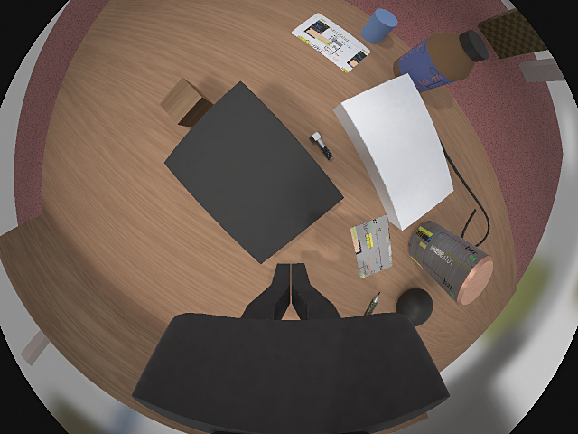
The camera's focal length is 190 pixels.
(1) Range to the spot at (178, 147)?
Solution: I'd estimate 14.3 centimetres.
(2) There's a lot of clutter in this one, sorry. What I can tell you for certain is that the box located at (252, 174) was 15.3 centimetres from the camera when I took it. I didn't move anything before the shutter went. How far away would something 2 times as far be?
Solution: That comes to 30.6 centimetres.
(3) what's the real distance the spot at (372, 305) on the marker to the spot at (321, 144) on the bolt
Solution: 25.2 centimetres
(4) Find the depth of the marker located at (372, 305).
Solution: The camera is 26.7 centimetres from the marker located at (372, 305).
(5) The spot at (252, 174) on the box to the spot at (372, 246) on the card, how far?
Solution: 18.4 centimetres
